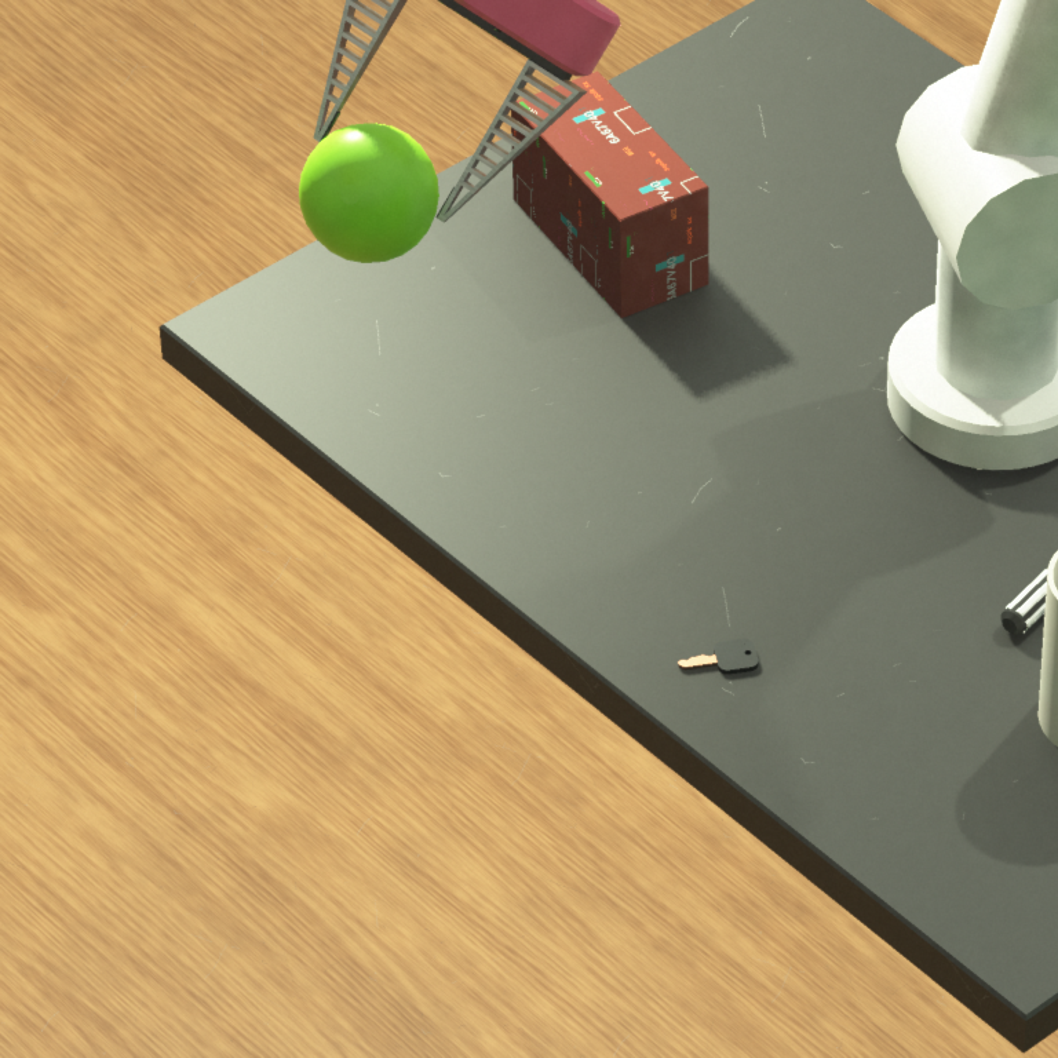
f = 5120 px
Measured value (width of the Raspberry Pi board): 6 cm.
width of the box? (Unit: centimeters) 13
